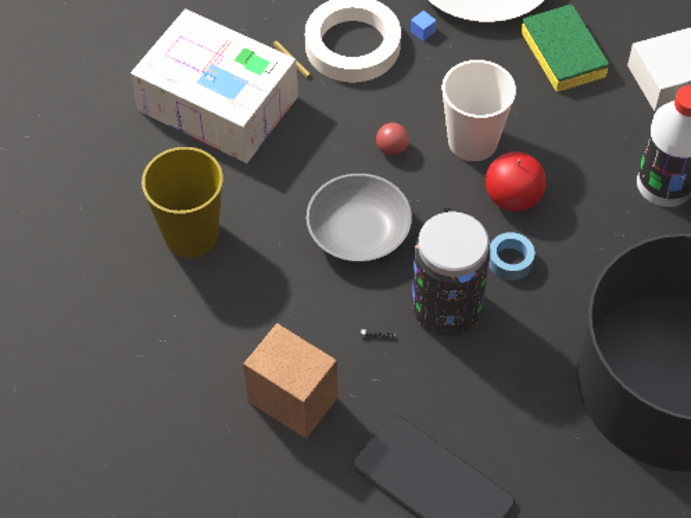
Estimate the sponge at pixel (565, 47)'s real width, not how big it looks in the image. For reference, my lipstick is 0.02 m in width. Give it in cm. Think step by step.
Depth ≈ 169.3 cm
Edge pixels: (540, 61), (589, 32)
Size in pixels = √((589 - 540)² + (61 - 32)²) = 57 px
Focal length ≈ 1480 px
Actual size = depth · size in pixels / focal length = 169.3 · 57 / 1480 = 6.5 cm
